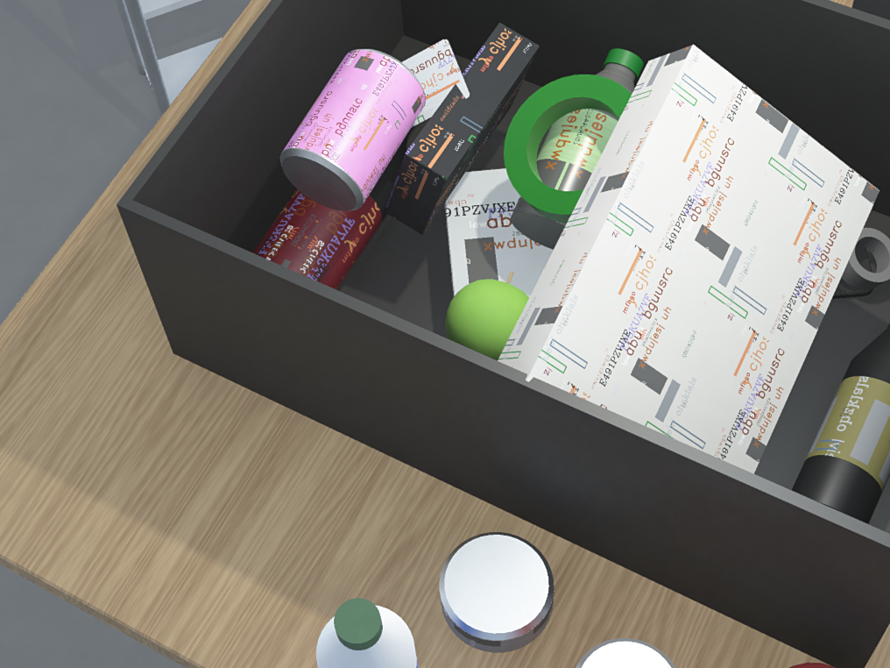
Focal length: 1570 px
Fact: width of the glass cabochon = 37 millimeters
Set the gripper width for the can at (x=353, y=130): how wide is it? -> The can at (x=353, y=130): about 72 millimeters.
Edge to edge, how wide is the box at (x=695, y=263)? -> I'd put it at 199 millimeters.
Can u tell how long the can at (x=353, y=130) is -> Around 126 millimeters, longest side.
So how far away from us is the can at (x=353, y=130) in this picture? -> Somewhere near 1184 millimeters.
